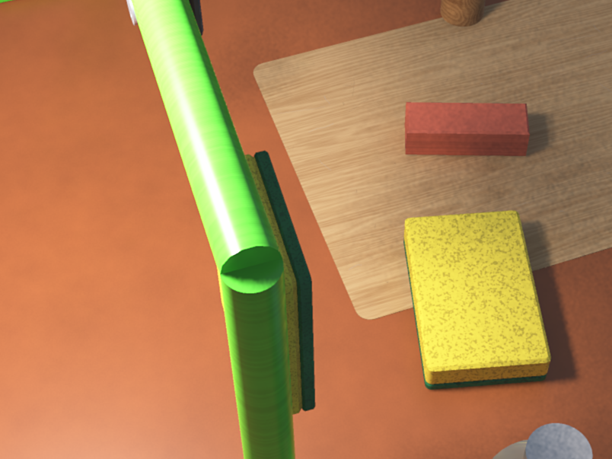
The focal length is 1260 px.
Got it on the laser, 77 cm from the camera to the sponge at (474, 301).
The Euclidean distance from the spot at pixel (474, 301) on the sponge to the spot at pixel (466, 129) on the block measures 14 cm.
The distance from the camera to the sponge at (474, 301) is 77 cm.
